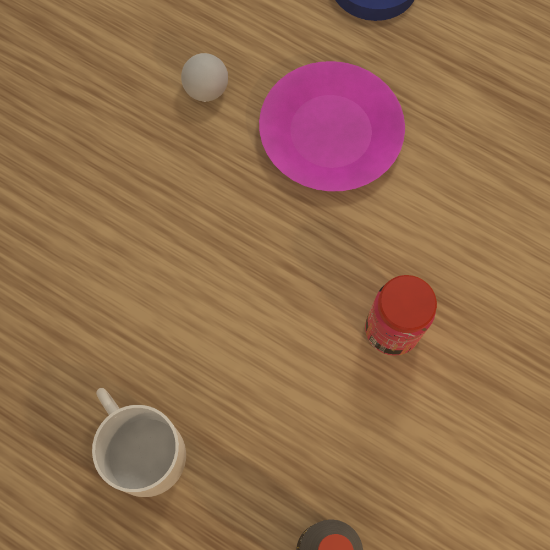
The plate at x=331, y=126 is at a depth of 39 inches.
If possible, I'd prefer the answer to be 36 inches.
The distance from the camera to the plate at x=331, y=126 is 39 inches.
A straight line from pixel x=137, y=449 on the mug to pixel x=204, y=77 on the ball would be 17 inches long.
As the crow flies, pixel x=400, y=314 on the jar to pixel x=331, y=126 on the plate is 12 inches.
